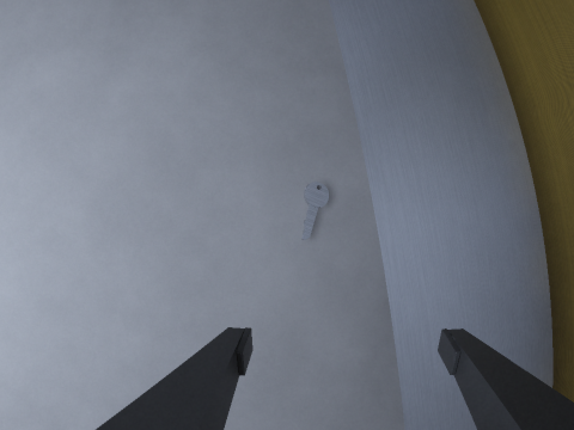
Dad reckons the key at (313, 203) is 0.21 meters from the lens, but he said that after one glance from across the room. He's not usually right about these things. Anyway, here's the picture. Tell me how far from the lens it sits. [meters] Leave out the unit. 0.258
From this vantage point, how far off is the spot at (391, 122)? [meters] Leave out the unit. 0.299
